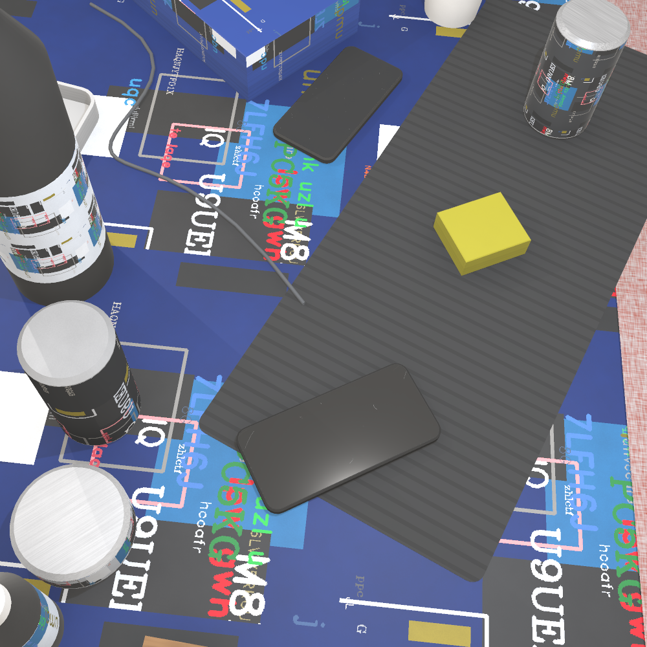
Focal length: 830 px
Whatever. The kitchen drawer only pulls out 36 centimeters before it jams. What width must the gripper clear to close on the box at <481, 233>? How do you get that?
Distance ≈ 74.7 cm
Opposite edges: (445, 245), (518, 220)
Span in pixels = √((518 − 445)² + (245 − 220)²) = 77 px
Physical span = distance × span in pixels ÷ focal length = 74.7 × 77 ÷ 830 = 6.9 cm
